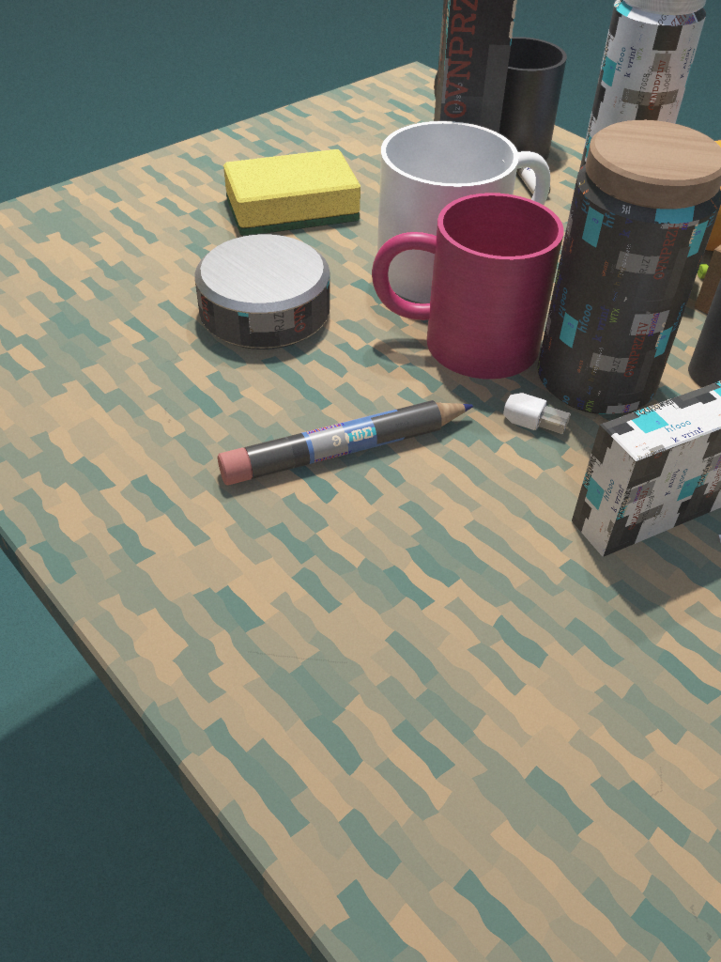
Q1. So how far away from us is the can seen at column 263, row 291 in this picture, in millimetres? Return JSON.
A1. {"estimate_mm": 544}

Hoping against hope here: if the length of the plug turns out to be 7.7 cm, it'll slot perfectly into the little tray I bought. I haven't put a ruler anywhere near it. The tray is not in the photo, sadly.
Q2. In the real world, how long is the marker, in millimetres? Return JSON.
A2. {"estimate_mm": 150}

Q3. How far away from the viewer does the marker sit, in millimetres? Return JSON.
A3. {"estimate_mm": 484}

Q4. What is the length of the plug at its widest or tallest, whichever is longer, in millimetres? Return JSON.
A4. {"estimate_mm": 36}

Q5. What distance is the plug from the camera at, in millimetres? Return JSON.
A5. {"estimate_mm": 505}

